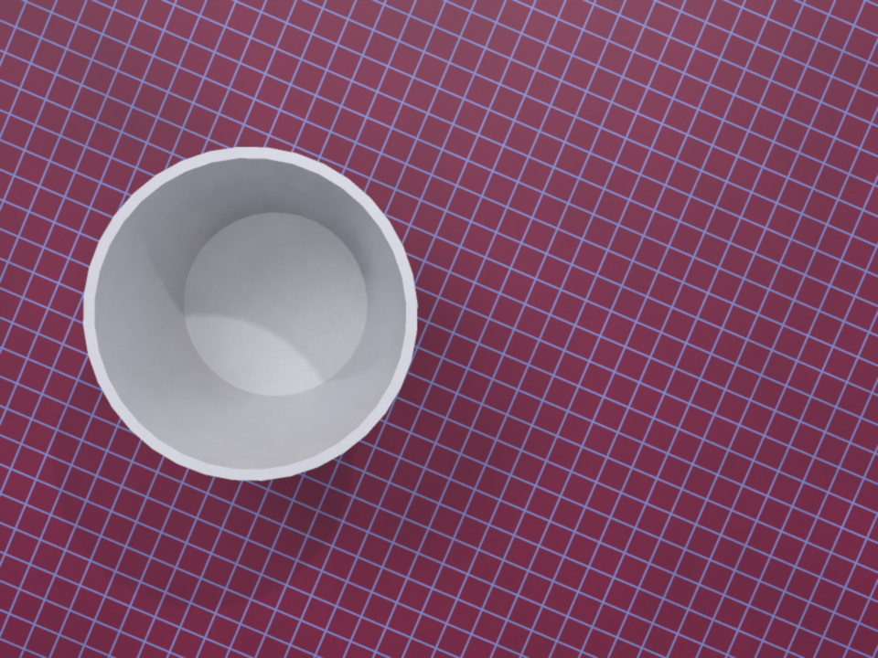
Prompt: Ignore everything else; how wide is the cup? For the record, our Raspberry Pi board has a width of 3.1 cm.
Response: Around 8.9 cm.

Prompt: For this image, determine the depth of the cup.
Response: Around 56 cm.

